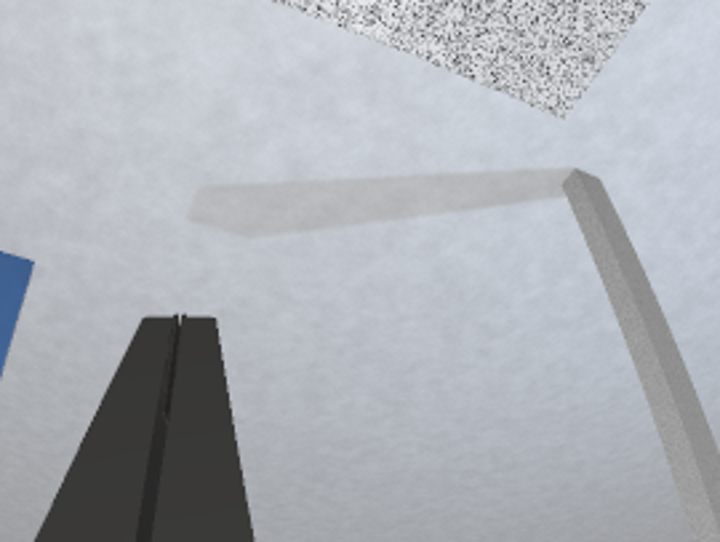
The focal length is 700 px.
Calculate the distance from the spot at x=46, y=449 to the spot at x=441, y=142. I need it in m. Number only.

1.95

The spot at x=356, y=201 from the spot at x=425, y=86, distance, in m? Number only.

0.35

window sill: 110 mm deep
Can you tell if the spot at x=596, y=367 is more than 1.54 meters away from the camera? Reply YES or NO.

YES

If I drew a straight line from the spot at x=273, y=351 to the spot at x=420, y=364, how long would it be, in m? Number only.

0.46

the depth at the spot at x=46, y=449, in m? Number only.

2.48

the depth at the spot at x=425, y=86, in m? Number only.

1.41

